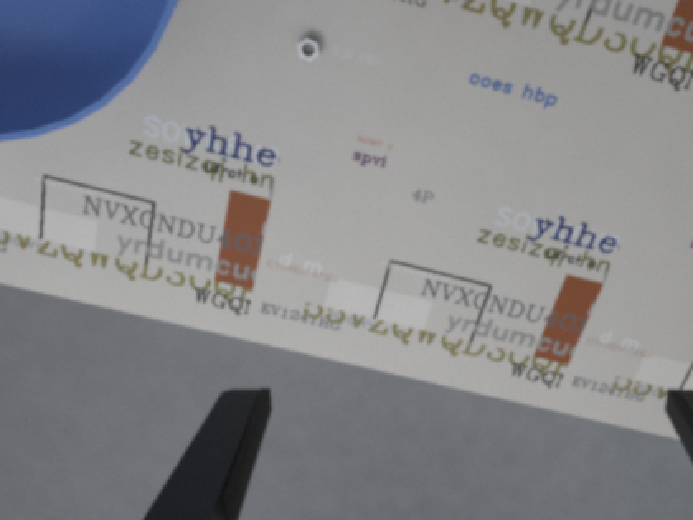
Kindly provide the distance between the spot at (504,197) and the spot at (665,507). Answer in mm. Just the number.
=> 1160
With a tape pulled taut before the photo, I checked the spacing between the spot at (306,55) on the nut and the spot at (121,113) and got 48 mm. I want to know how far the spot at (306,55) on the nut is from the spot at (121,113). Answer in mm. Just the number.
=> 48
